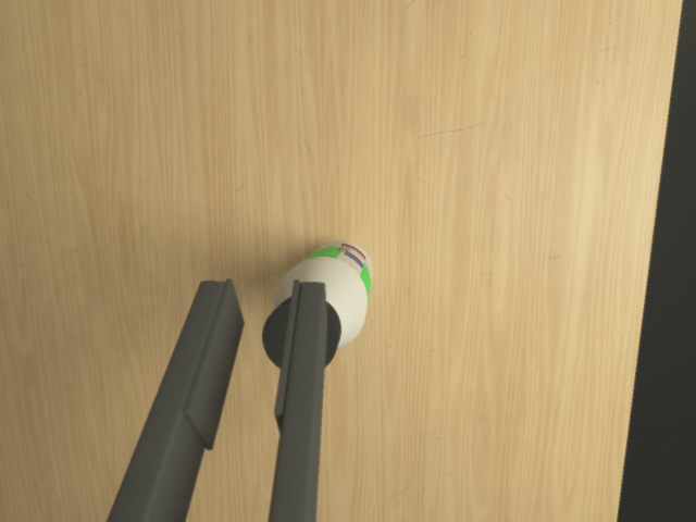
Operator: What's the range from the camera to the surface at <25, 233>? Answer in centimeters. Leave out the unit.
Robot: 31.2
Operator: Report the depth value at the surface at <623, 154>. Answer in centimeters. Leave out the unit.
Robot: 26.1
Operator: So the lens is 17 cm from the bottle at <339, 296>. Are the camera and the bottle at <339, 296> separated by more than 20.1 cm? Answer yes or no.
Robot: No.
